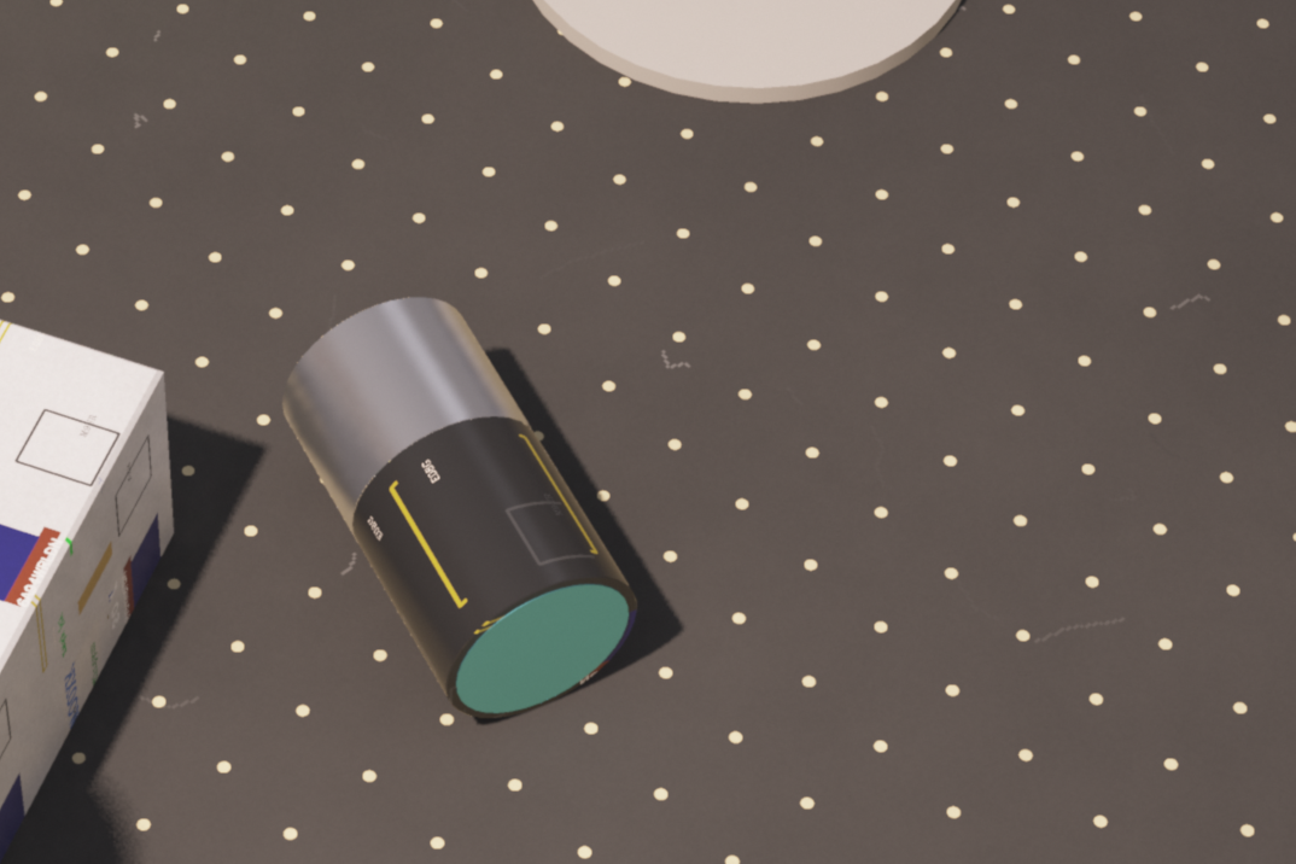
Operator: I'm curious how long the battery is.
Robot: 6.8 cm
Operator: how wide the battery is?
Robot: 3.2 cm
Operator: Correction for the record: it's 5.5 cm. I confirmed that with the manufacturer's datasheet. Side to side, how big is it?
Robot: 5.5 cm
